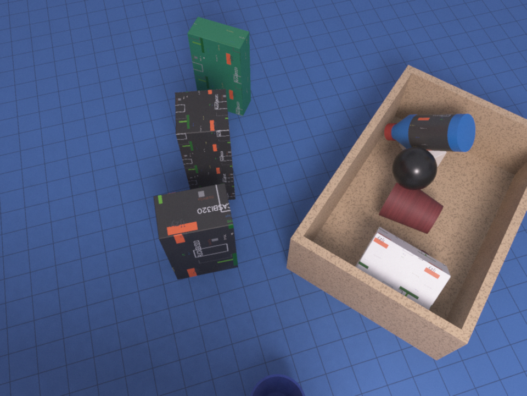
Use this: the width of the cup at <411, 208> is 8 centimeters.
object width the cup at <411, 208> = 8 centimeters.
